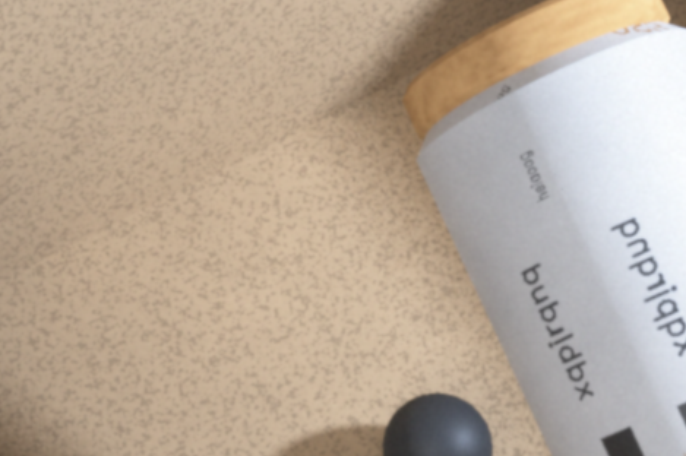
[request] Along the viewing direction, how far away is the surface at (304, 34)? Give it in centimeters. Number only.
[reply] 75
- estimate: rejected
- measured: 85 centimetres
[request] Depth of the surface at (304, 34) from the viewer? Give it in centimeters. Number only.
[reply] 85
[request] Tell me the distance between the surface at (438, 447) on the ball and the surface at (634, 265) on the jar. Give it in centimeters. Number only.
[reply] 19.8
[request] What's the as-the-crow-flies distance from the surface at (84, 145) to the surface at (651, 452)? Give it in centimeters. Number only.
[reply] 33.3
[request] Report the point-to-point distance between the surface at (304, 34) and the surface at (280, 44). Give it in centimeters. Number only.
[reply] 1.2
